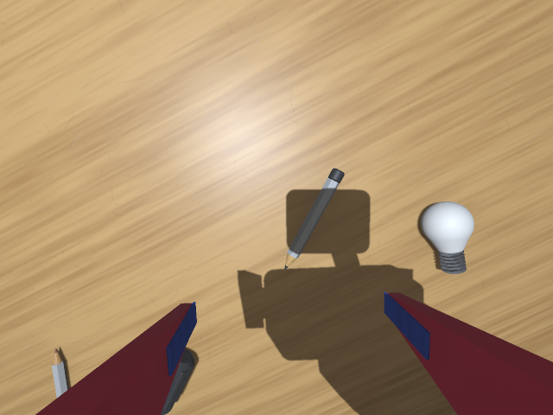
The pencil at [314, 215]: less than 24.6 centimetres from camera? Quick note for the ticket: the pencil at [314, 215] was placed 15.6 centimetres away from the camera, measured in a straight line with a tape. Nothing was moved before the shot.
yes
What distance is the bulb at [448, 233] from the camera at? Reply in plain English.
It's 14.1 centimetres away.
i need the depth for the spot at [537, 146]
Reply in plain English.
15.9 centimetres from the camera.
